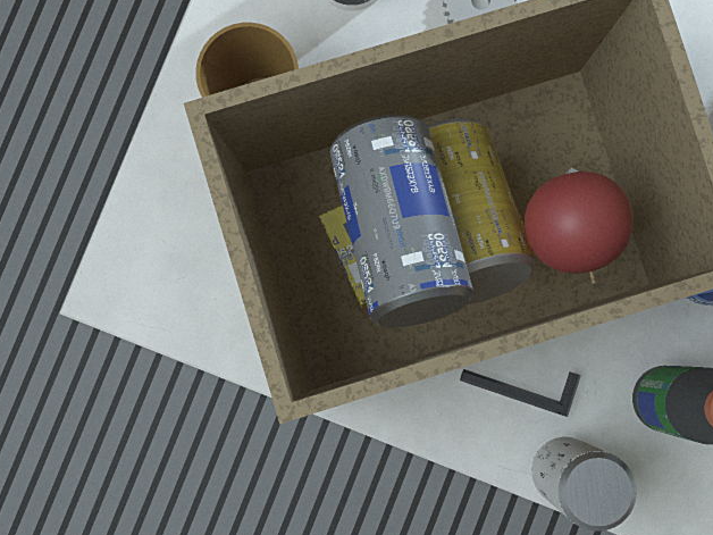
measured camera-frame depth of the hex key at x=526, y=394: 0.864m
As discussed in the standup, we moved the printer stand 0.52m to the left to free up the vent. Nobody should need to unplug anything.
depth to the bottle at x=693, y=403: 0.734m
